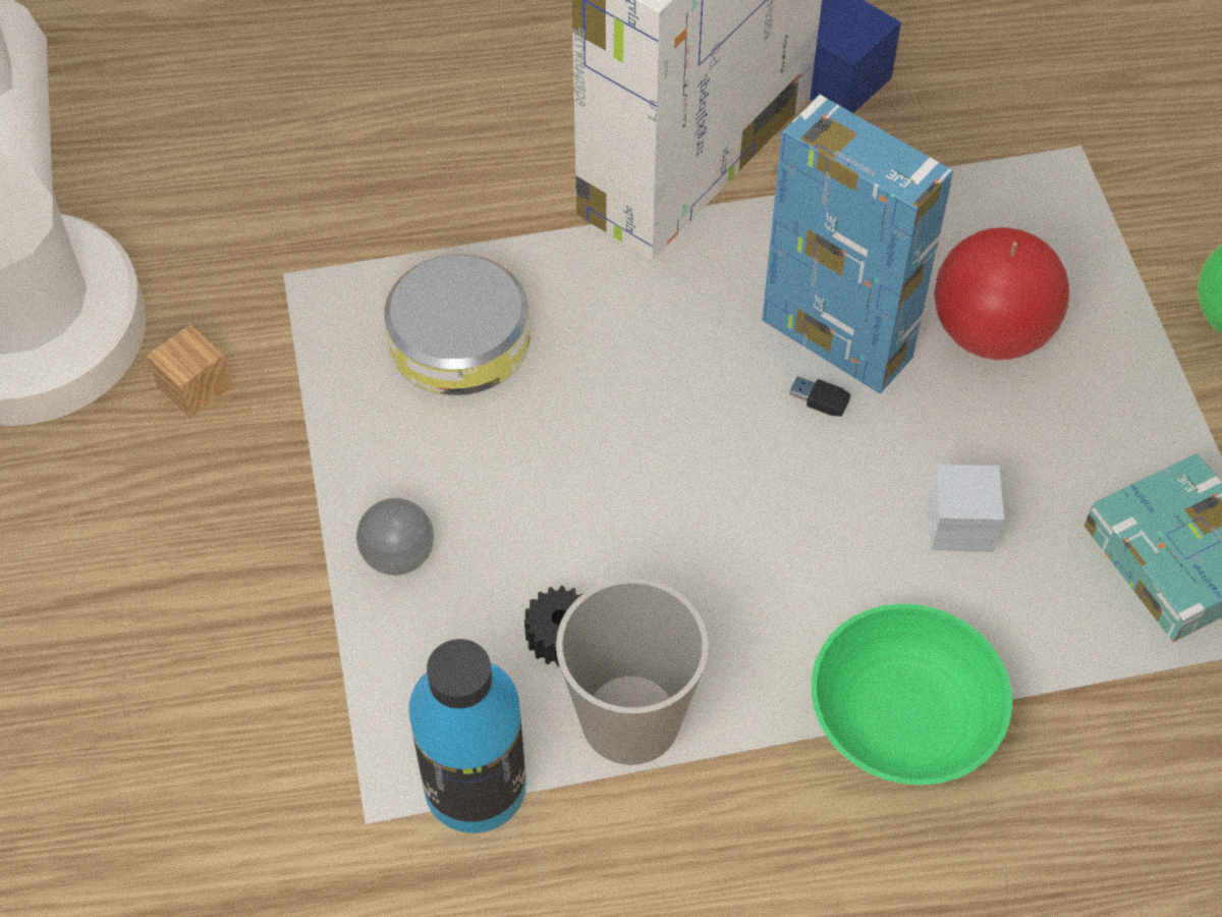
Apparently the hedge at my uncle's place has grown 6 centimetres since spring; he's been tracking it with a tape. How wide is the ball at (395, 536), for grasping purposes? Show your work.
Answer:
Depth ≈ 107.5 cm
Edge pixels: (368, 563), (422, 509)
Span in pixels = √((422 − 368)² + (563 − 509)²) = 76 px
Focal length ≈ 1970 px
Actual span = depth × span in pixels / focal length = 107.5 × 76 / 1970 = 4.1 cm
